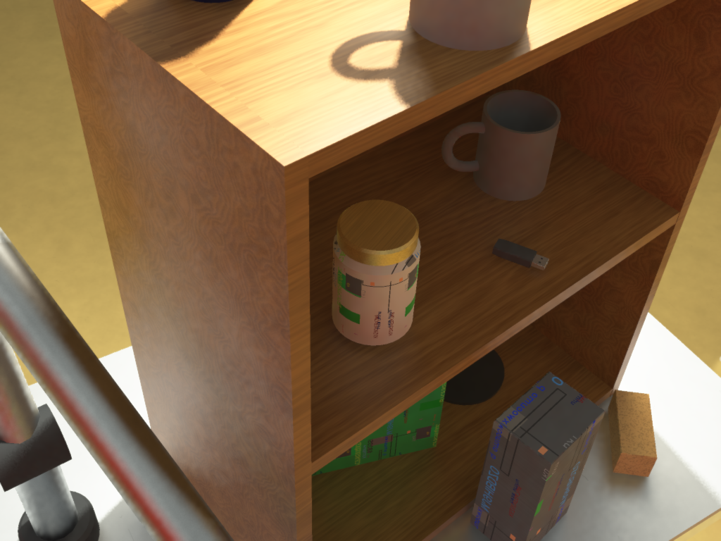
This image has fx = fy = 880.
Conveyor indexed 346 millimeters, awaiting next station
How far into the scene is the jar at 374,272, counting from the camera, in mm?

628 millimeters.

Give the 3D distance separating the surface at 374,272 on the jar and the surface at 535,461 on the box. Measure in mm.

roughly 250 millimeters

